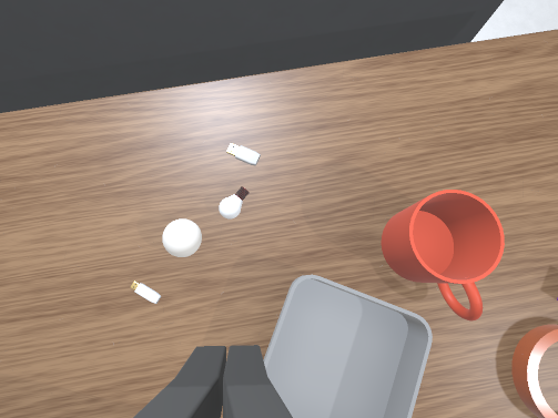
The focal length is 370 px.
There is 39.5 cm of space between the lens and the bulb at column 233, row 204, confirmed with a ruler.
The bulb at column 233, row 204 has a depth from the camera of 39.5 cm.
